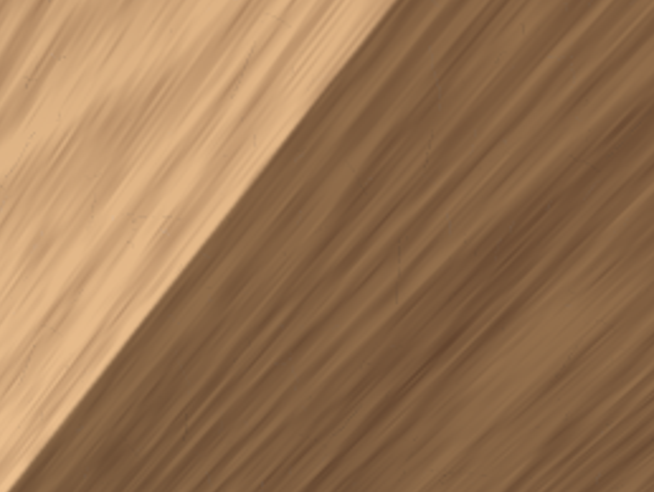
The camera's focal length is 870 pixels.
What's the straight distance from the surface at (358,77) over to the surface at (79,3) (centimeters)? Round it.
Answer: 11 cm
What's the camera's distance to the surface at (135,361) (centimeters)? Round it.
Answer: 40 cm
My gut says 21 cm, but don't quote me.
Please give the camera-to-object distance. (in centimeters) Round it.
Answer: 40 cm
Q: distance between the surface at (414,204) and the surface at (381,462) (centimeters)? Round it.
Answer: 12 cm
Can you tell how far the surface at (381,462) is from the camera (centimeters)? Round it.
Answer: 38 cm
